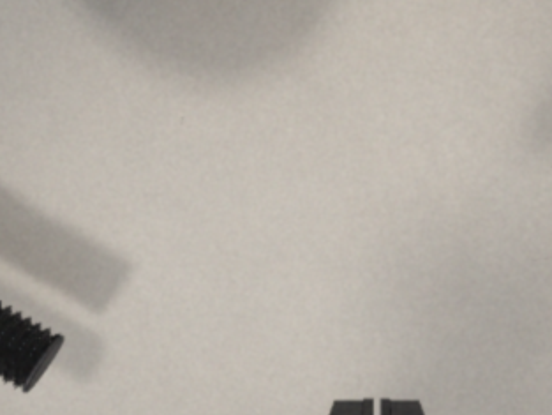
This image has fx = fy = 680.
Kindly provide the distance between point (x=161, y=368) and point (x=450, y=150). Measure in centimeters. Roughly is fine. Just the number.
10

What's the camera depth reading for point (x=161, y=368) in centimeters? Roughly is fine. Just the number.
19

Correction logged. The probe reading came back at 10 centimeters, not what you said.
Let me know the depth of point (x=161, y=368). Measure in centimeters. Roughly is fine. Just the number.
10

